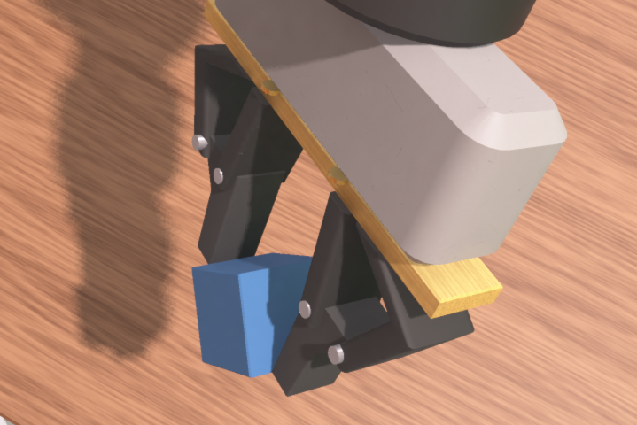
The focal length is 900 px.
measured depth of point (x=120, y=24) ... 552 mm
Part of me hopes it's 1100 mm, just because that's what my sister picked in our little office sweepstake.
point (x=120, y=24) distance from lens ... 552 mm
